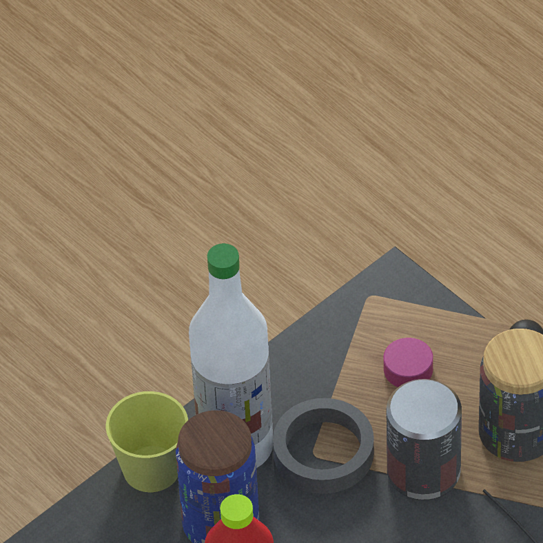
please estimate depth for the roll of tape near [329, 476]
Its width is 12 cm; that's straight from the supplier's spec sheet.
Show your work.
Real size = 12.0 cm, as given
Edge pixels: (273, 446), (373, 446)
Apparent size = 373 − 273 = 100 px
Focal length ≈ 3460 px
Depth = focal length × real size / apparent size = 3460 × 12.0 / 100 = 415.2 cm
